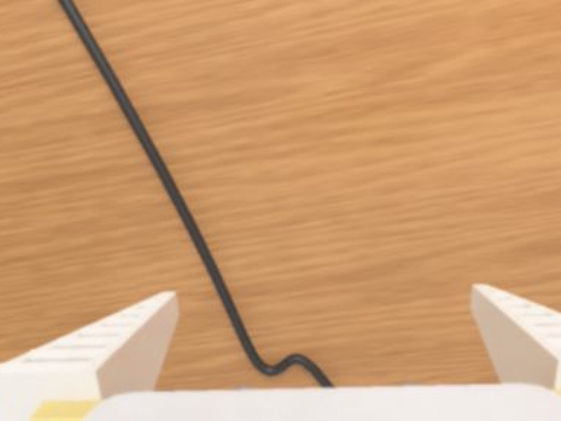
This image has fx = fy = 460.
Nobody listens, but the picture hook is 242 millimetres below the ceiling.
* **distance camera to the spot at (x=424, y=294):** 272 millimetres
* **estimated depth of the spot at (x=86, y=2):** 239 millimetres
